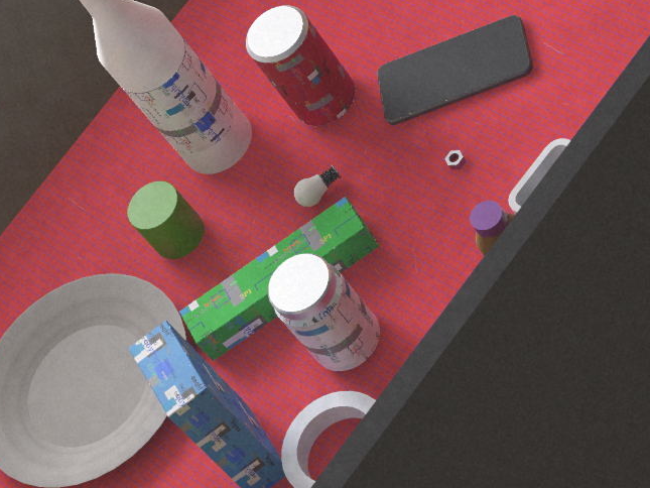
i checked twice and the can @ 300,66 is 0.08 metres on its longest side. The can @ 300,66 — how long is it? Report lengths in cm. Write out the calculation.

True size ≈ 8.0 cm (your figure)
Answer: 8.0 cm
